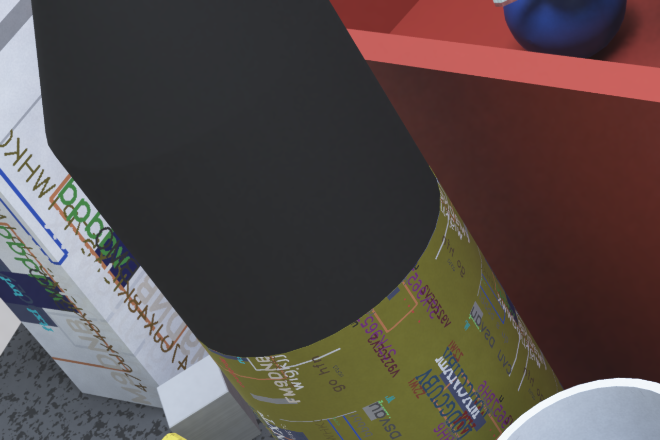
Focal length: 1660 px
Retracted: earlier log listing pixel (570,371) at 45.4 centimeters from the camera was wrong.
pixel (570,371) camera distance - 61.6 centimeters
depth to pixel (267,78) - 42.8 centimeters
